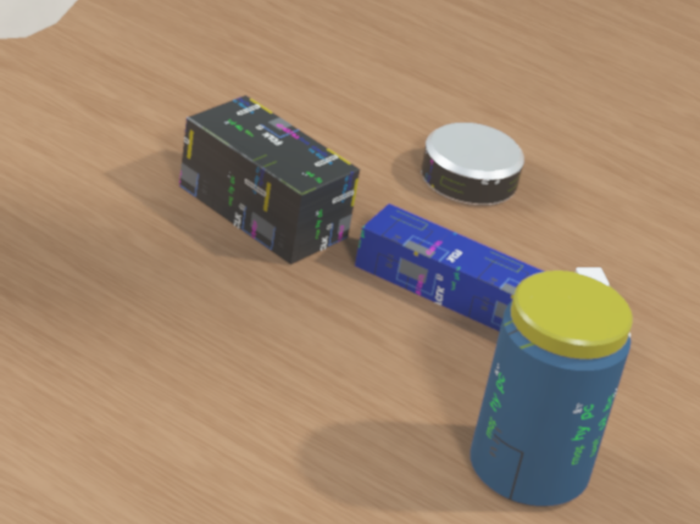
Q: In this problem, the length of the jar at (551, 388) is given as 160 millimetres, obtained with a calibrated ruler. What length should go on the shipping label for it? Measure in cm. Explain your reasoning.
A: Actual span ≈ 16.0 cm (from the question)
So the length is 16.0 cm.
